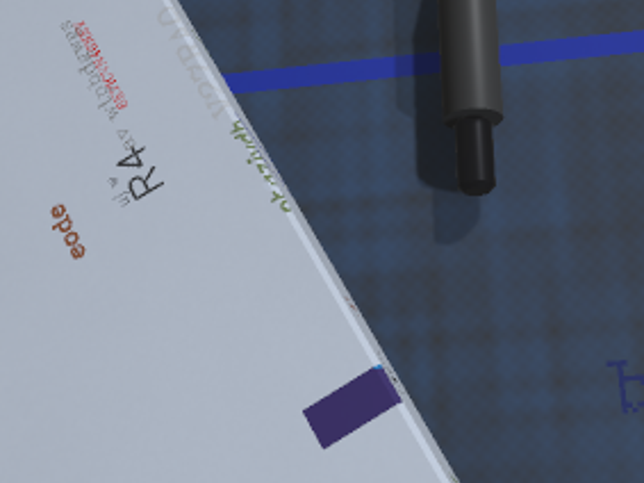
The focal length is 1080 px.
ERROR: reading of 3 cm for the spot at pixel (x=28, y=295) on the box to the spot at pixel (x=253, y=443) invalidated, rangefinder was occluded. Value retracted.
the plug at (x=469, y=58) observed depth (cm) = 15
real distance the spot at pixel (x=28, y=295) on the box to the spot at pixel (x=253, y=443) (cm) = 4
